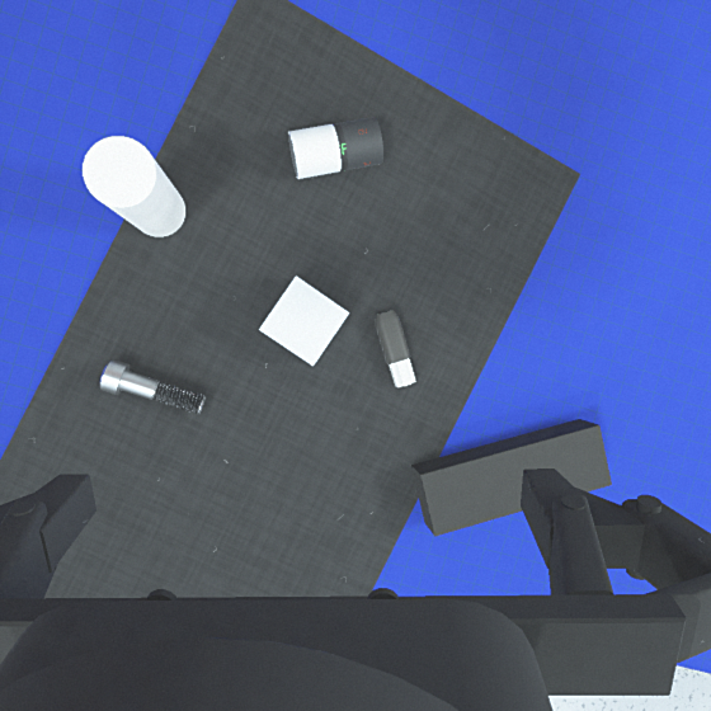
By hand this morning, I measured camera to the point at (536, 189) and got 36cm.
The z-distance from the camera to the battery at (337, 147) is 32cm.
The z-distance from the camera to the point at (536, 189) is 36cm.
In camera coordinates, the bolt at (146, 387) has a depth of 32cm.
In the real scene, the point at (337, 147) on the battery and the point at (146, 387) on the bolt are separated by 16cm, point to point.
